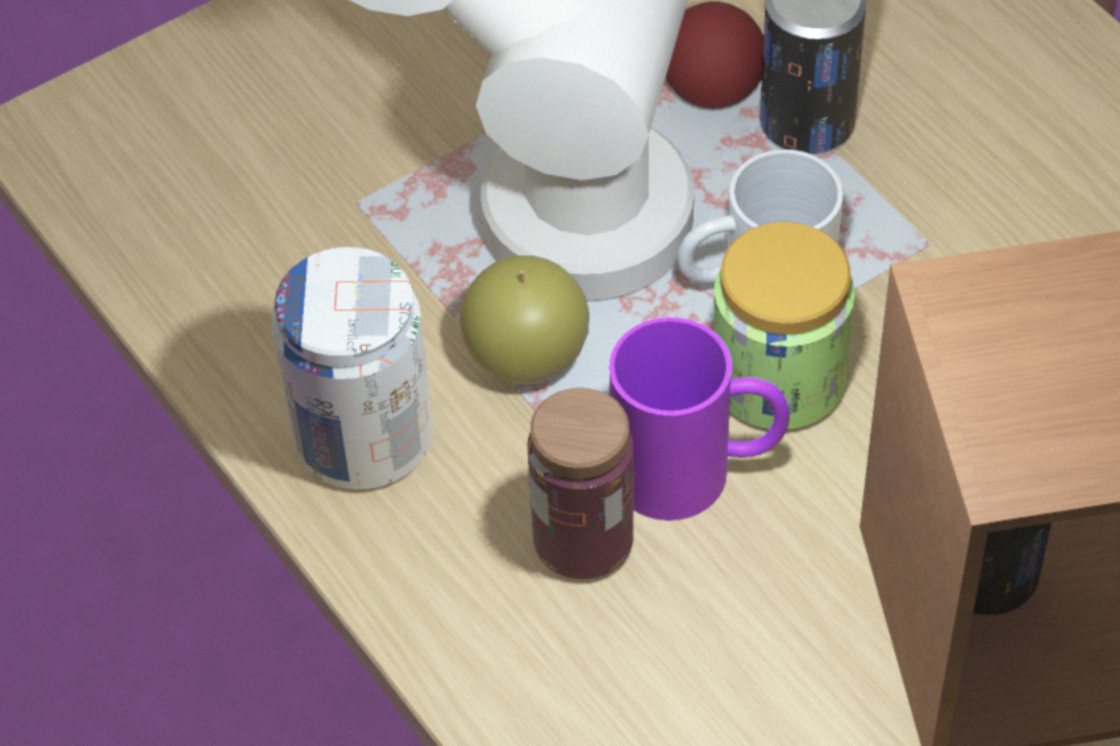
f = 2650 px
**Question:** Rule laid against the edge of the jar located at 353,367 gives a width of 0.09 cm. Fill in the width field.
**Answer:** About 0.09 meters, going by the photo. Is 0.09 cm a typo?

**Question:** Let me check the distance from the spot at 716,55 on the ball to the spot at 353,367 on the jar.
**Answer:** 0.38 meters

